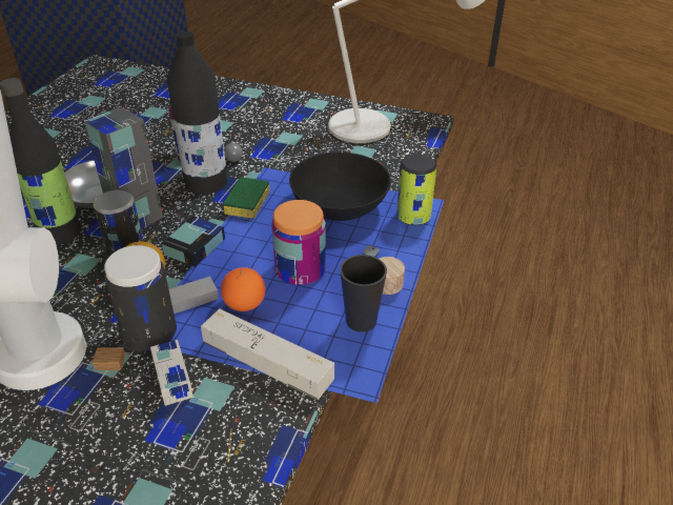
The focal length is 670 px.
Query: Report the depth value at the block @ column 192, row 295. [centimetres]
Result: 109.1 cm.
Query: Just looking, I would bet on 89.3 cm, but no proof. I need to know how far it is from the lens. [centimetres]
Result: 109.1 cm.
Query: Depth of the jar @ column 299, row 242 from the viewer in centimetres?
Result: 107.4 cm.
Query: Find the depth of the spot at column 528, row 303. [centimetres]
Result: 213.5 cm.
